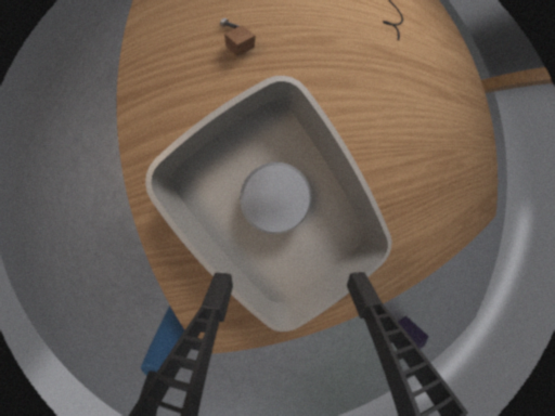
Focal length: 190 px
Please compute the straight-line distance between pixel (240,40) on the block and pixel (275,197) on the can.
21.9 cm

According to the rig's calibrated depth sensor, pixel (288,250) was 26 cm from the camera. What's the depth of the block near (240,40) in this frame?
17.4 cm

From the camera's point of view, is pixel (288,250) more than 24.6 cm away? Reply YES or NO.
YES

